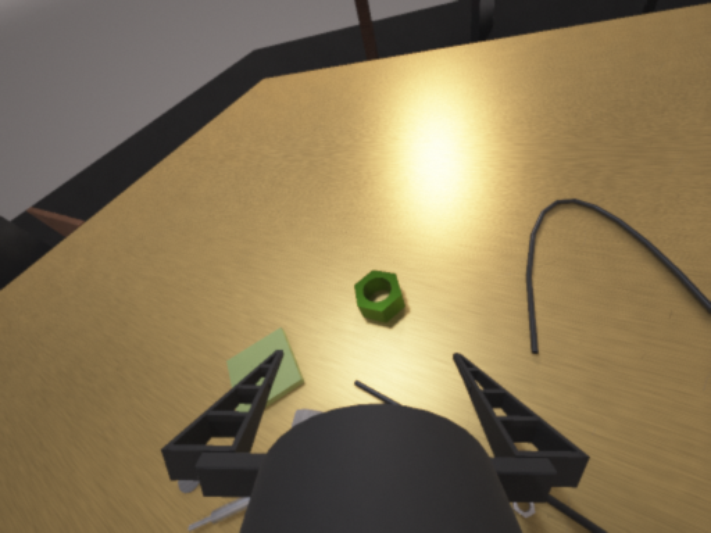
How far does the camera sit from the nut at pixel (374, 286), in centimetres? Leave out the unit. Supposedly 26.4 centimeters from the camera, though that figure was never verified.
26

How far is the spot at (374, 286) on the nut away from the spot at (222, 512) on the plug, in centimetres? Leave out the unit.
19

